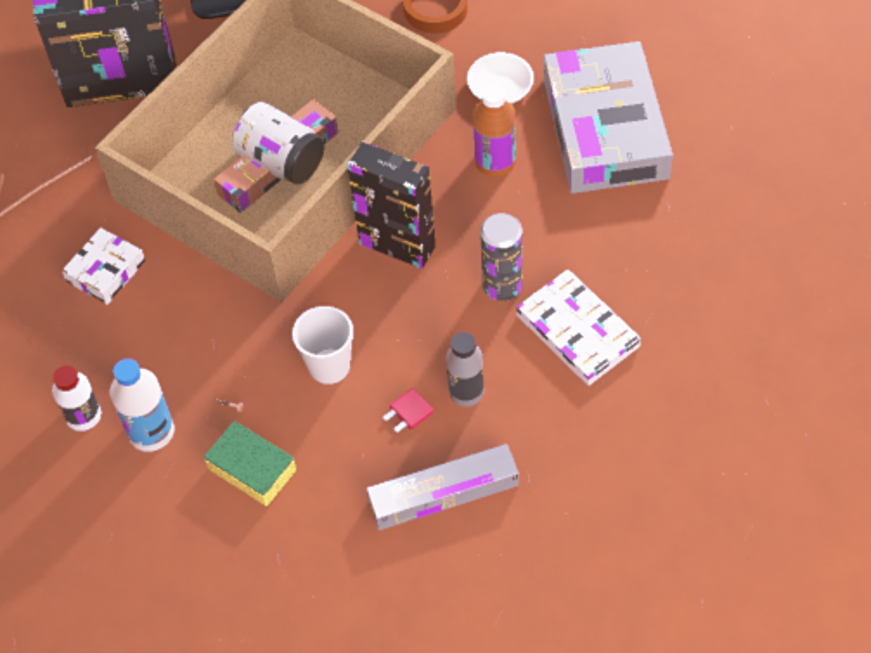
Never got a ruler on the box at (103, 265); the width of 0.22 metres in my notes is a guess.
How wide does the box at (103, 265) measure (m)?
0.09 metres
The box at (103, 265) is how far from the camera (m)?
2.21 metres
